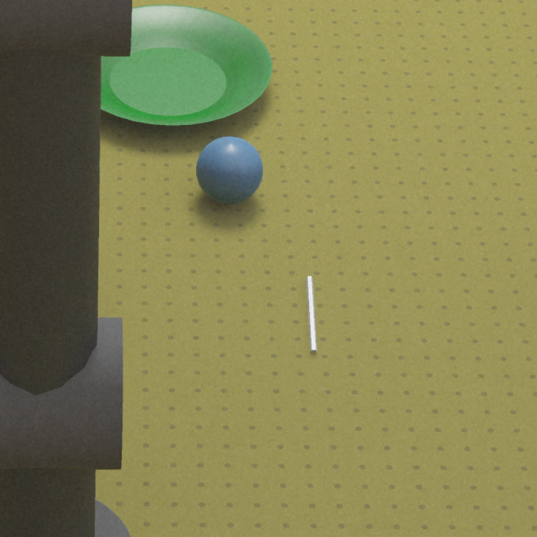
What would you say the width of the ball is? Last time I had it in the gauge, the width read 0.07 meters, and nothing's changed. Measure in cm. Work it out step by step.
Physical size = 7.0 cm (given)
Answer: 7.0 cm
